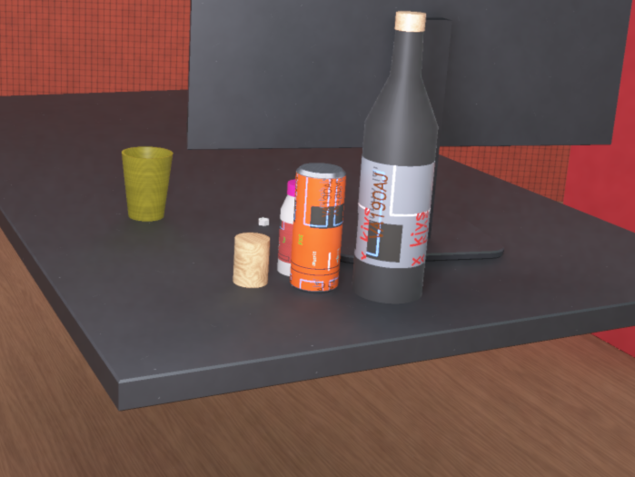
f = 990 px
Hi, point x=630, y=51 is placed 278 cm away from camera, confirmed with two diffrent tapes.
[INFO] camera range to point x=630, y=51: 278 cm.
